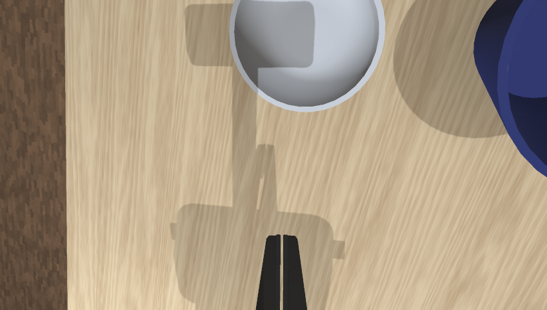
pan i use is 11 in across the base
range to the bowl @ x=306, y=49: 9 in
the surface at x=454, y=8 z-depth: 8.1 in
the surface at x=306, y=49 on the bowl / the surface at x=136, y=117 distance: 5.2 in
